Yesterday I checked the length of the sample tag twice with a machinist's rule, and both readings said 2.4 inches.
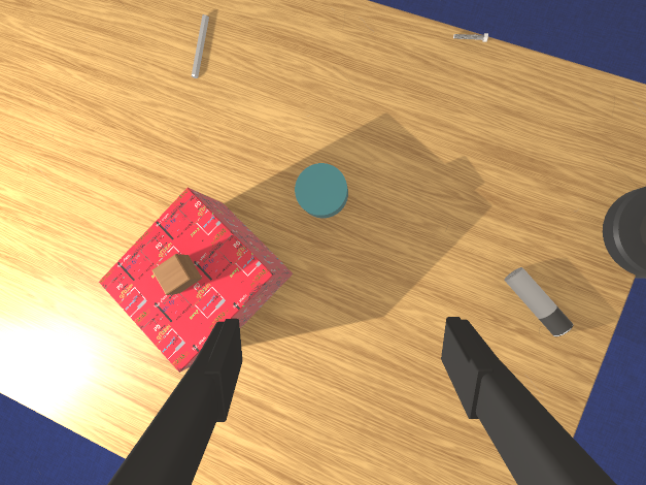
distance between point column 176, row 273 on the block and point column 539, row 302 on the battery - 13.1 inches
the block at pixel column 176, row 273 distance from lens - 12.5 inches
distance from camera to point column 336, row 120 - 16.8 inches
